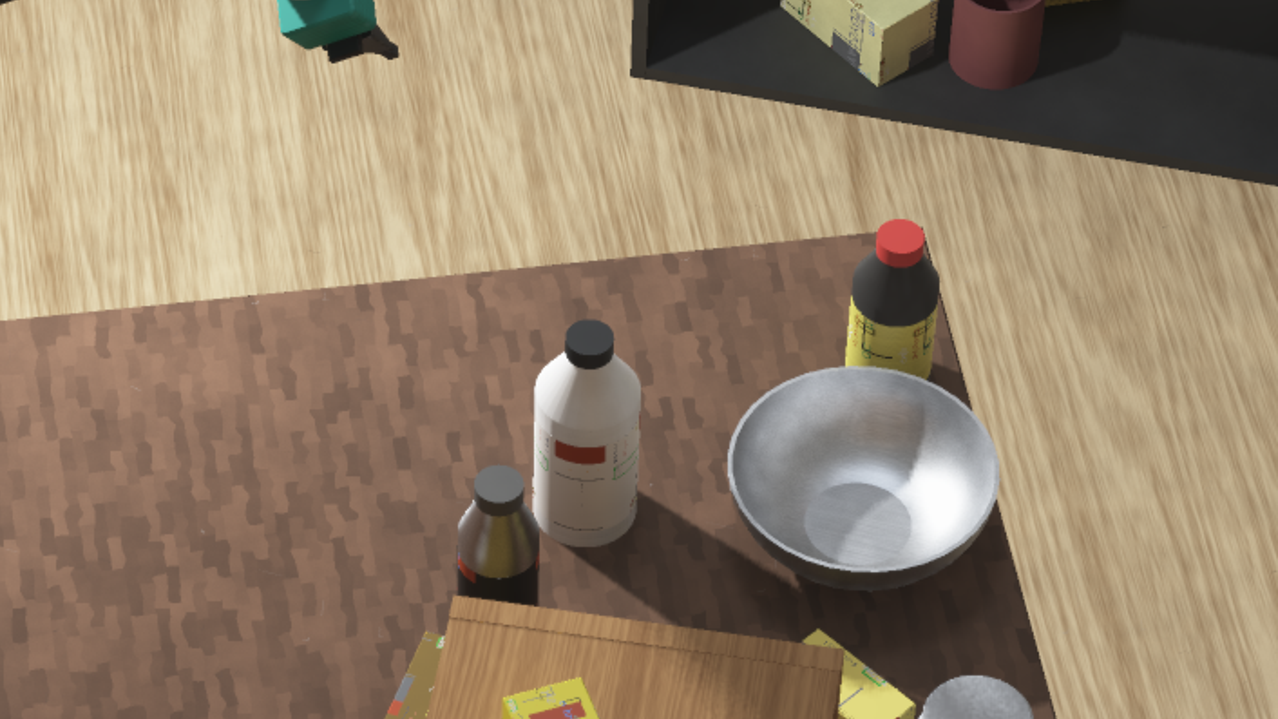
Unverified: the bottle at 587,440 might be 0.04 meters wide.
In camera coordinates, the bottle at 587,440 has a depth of 3.06 meters.
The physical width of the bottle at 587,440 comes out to 0.06 meters.
